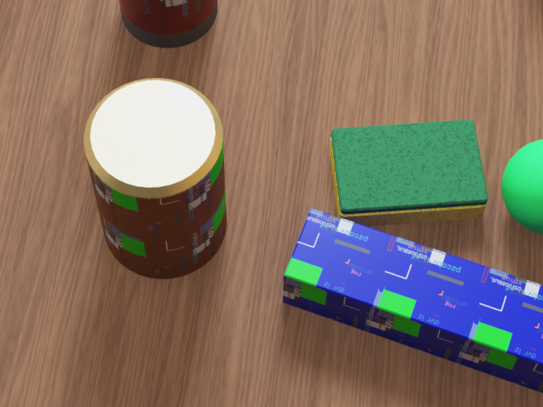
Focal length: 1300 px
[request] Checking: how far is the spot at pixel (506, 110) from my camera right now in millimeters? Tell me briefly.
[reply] Looks like 826 mm.
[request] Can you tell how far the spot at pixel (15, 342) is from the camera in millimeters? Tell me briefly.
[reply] Somewhere near 750 mm.
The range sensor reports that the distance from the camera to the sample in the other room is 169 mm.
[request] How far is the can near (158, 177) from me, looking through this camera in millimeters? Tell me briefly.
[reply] 675 mm or so.
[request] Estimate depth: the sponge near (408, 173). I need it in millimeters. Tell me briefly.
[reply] Maybe 776 mm.
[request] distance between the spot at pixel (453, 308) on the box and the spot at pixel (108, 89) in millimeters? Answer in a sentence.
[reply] They're about 267 mm apart.
